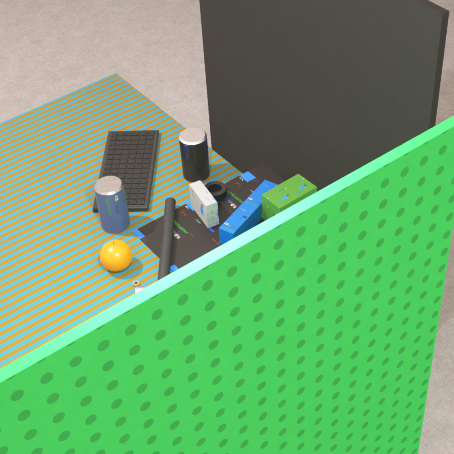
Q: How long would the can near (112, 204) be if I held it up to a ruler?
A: 0.13 m
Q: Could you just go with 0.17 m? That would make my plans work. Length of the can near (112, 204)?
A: 0.13 m
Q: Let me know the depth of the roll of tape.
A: 2.16 m
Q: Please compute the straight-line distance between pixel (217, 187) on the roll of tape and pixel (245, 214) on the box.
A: 0.16 m
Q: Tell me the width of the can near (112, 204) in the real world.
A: 0.07 m
